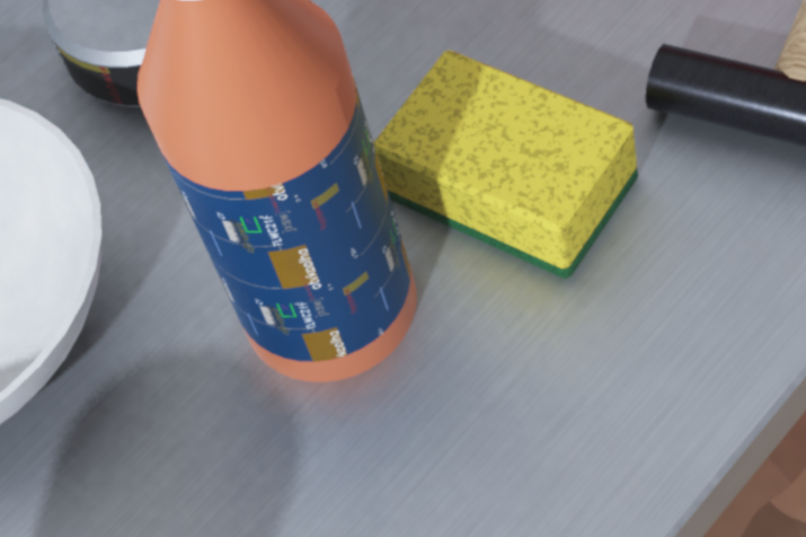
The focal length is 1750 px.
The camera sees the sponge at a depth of 25.7 inches.
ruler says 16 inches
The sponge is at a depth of 16 inches.
